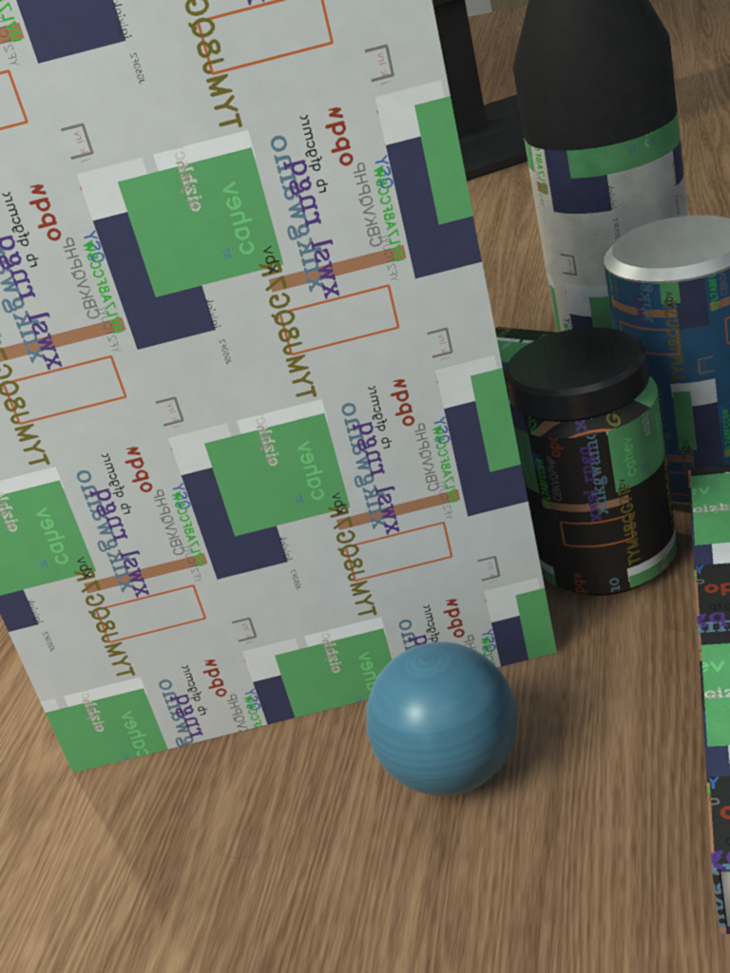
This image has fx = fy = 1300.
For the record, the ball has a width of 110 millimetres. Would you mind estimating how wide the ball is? 110 millimetres
